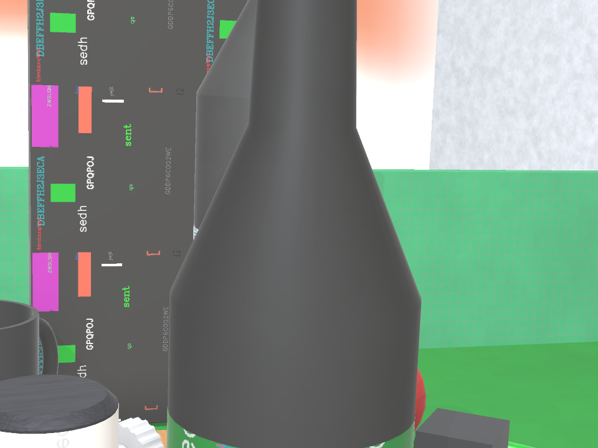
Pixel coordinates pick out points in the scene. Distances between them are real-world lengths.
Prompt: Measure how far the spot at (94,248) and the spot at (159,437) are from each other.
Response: Approximately 14.4 cm.

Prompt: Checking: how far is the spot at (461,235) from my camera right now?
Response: Its depth is about 109 cm.

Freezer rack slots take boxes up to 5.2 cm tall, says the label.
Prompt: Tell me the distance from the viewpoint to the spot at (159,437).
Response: Somewhere near 61.7 cm.

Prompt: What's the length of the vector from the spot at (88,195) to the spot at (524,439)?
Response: About 34 cm apart.

